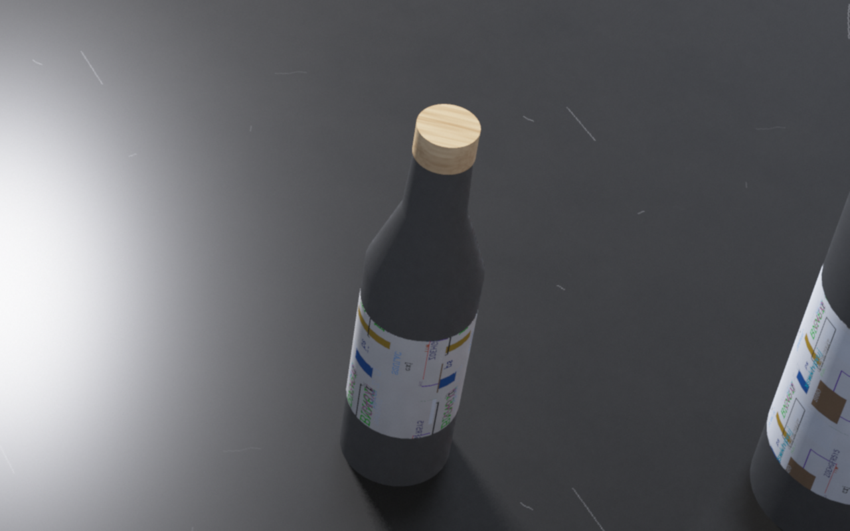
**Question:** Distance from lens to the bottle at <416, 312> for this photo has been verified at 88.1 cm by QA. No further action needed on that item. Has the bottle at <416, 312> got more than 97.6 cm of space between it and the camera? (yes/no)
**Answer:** No.

